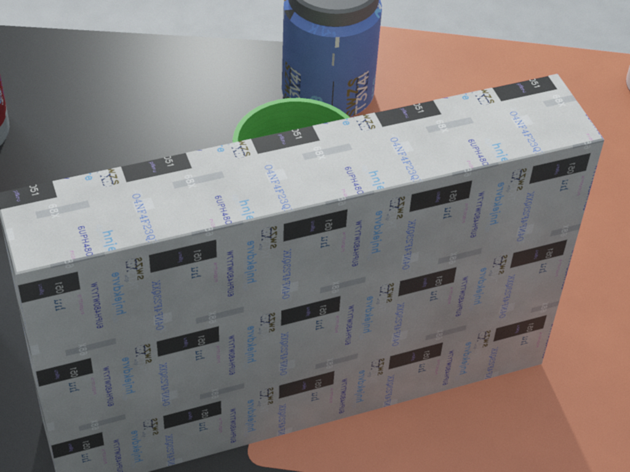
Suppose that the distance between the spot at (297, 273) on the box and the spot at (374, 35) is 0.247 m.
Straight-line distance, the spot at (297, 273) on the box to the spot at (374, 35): 0.247 m.
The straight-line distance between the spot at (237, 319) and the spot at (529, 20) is 1.192 m.
